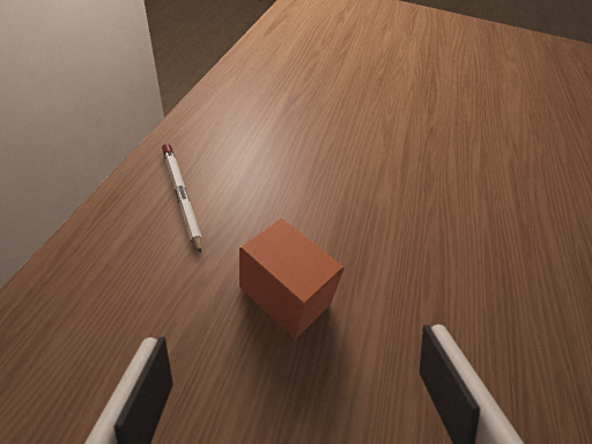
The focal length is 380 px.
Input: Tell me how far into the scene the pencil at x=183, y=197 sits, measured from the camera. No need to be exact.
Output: Approximately 30cm
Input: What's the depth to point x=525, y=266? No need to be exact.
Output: Approximately 30cm
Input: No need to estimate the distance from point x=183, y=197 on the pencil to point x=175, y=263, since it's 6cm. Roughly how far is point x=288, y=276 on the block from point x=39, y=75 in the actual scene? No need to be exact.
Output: Approximately 66cm
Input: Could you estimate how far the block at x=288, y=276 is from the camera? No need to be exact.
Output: Approximately 23cm
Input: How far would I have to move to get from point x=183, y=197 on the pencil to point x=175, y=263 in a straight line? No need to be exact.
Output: 6cm
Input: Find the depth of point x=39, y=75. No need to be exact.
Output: Approximately 65cm
